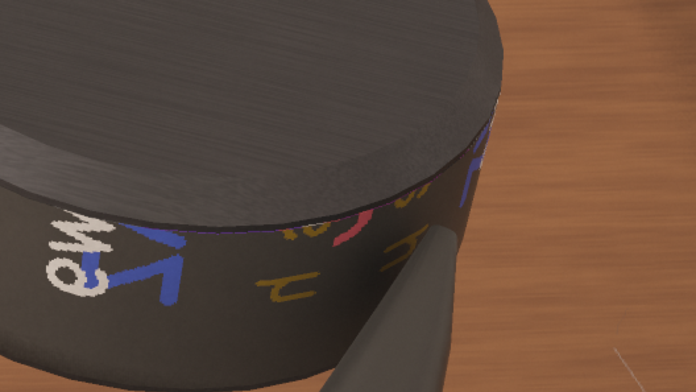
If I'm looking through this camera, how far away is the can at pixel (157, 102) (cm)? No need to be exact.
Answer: About 27 cm from the camera.
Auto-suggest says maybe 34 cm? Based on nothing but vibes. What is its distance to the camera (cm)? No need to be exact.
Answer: Depth: 27 cm.
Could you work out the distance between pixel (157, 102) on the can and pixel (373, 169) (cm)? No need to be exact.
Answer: Around 3 cm.
